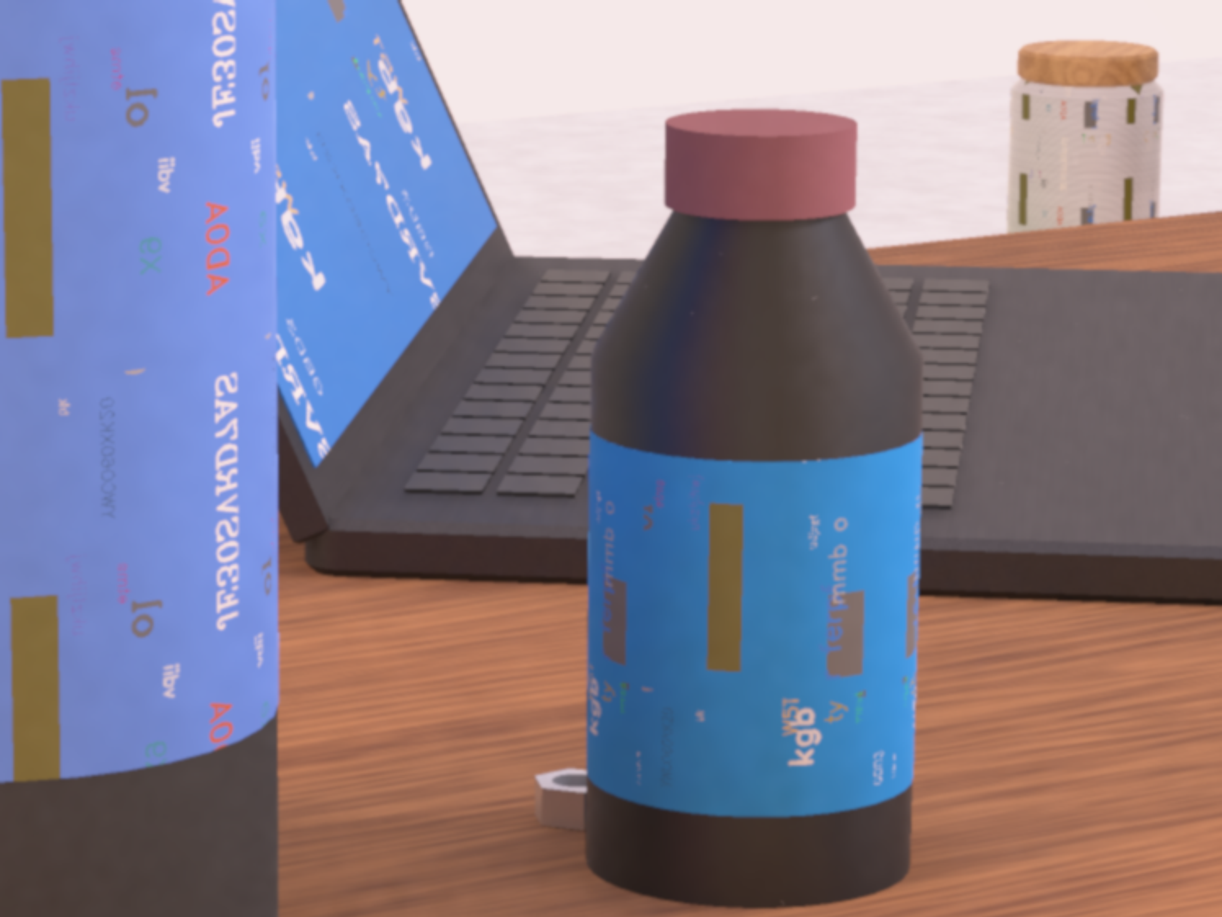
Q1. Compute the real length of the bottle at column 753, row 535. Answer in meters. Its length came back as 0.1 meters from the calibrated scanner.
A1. 0.1 meters.

